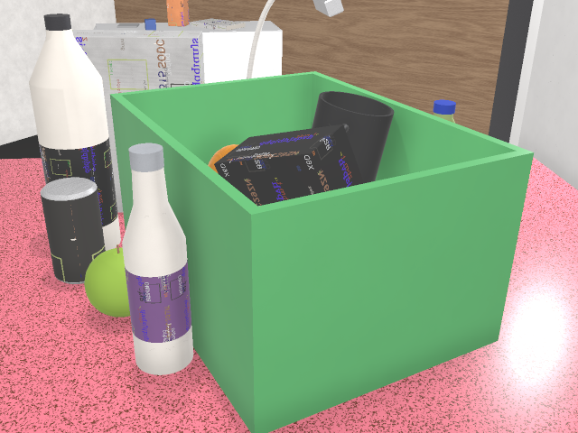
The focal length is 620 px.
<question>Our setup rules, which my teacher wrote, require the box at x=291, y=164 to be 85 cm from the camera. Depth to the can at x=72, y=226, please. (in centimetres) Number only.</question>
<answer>74.3</answer>
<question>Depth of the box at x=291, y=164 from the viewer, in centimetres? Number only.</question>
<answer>61.7</answer>
